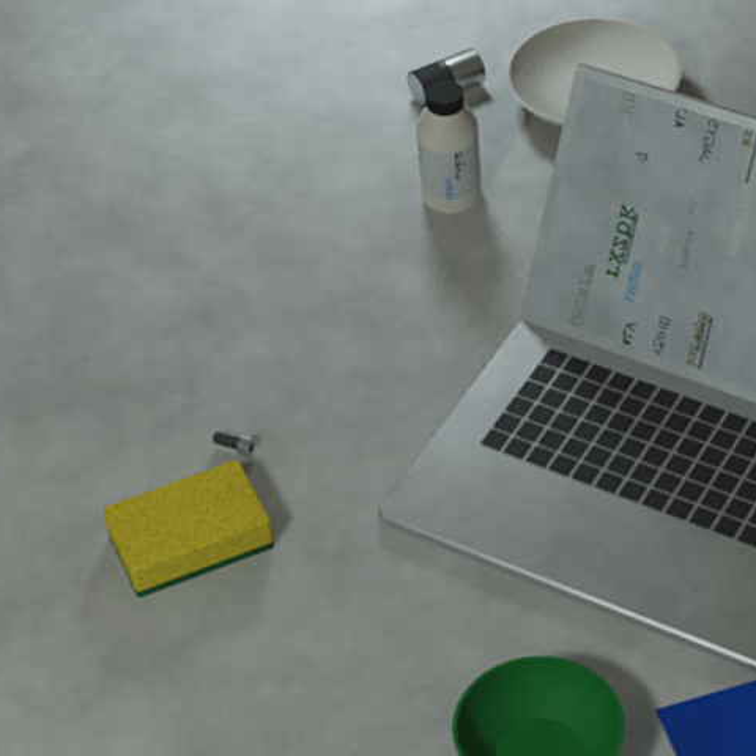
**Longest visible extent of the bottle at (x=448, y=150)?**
0.11m

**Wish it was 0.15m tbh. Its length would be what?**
0.11m

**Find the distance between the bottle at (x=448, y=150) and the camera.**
1.86m

